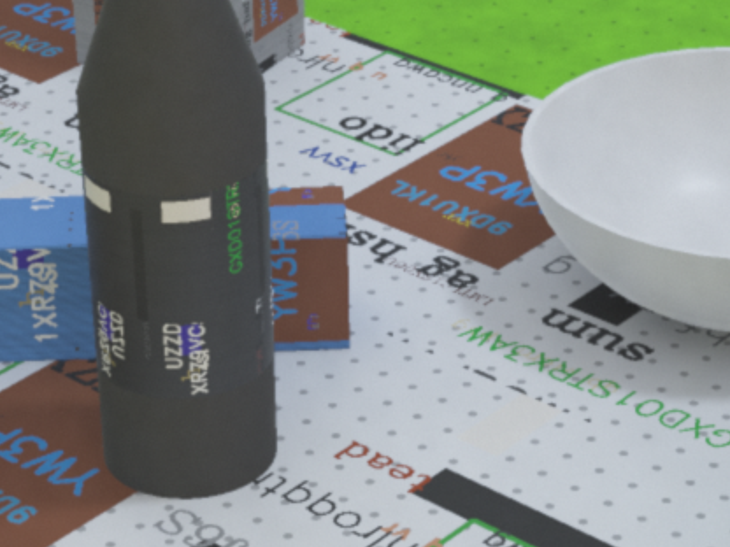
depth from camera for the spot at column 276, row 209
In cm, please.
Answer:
95.7
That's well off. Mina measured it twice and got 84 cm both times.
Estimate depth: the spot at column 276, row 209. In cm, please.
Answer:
84
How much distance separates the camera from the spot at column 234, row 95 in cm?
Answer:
72
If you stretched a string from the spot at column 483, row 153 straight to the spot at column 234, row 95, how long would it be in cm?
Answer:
25.5
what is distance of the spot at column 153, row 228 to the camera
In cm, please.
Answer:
72.9
